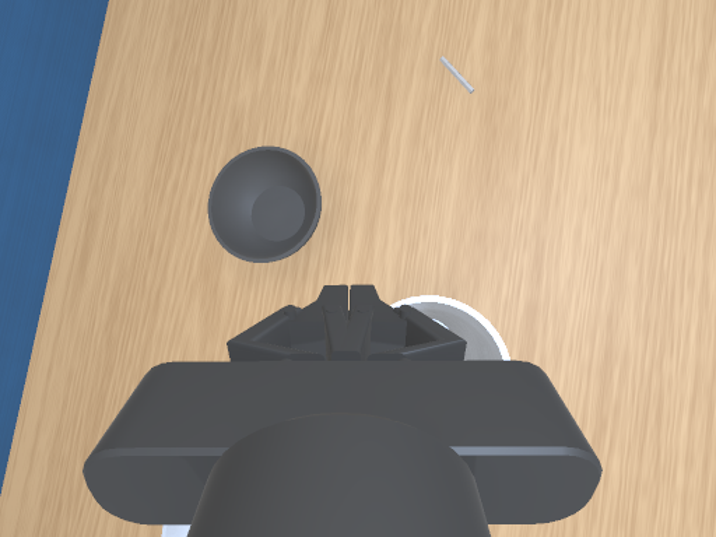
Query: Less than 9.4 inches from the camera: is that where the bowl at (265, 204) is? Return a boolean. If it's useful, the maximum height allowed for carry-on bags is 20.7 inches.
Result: false
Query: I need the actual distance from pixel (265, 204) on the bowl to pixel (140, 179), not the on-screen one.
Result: The distance from pixel (265, 204) on the bowl to pixel (140, 179) is 4.9 inches.
